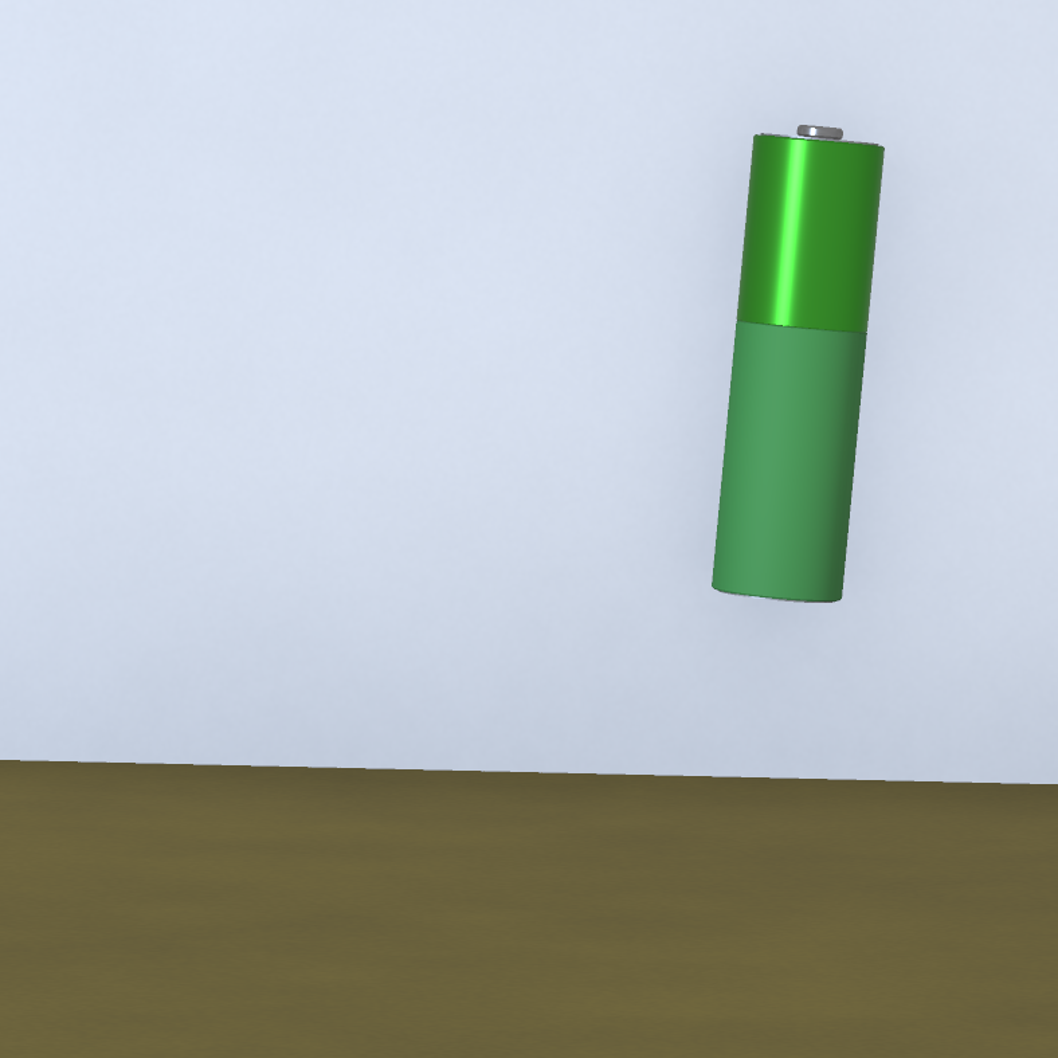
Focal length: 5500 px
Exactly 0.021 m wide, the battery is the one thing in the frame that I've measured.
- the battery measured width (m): 0.021
